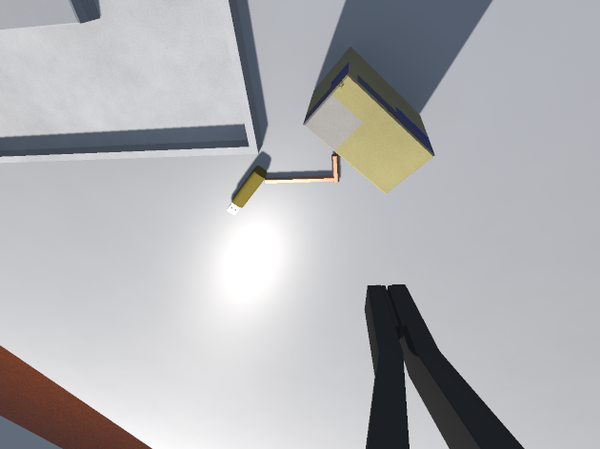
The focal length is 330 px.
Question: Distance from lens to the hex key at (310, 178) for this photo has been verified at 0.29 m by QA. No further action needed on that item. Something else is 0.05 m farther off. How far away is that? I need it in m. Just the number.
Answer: 0.34

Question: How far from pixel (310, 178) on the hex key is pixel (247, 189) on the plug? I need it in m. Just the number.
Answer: 0.057

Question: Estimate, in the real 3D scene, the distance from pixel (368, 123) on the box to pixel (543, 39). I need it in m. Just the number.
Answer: 0.127

